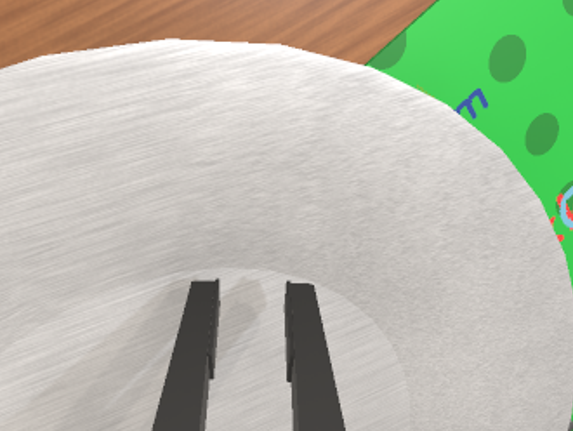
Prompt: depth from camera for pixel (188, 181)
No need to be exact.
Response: 10 cm

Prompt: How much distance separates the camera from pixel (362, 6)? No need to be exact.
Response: 11 cm

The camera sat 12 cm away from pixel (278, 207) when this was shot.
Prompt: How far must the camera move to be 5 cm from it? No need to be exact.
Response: 7 cm

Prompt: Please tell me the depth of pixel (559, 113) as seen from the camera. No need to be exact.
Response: 16 cm

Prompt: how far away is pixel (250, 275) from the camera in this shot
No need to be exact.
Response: 13 cm

